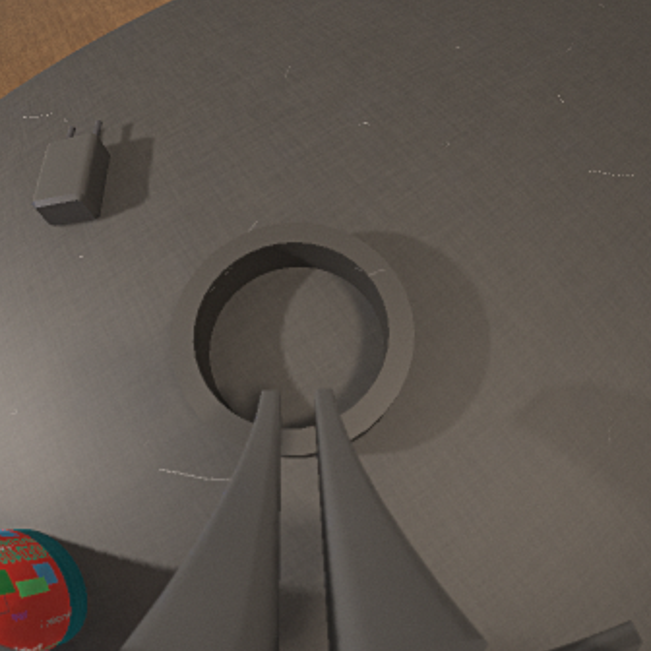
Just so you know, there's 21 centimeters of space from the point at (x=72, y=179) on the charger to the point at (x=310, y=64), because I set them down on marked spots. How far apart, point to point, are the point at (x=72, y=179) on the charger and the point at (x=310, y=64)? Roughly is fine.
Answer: The answer is 21 centimeters.
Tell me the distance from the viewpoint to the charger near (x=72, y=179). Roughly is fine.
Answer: It's 27 centimeters away.
